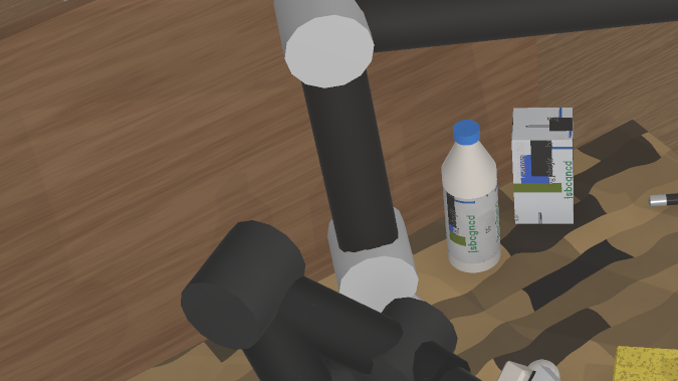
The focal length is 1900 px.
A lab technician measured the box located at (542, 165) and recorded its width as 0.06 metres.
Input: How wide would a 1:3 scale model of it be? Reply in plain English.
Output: Going by the figure you gave, it's 0.02 metres.
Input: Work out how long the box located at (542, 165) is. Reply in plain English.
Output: 0.12 metres.
